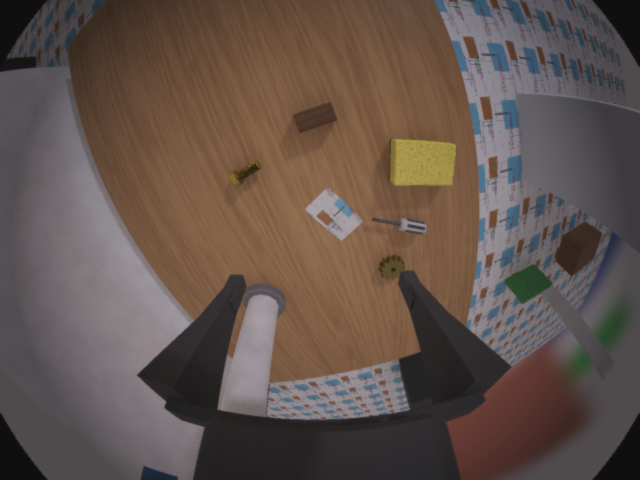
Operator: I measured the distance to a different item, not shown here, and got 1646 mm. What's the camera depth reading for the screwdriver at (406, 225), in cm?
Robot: 35.9 cm
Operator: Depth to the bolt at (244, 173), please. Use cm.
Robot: 31.2 cm
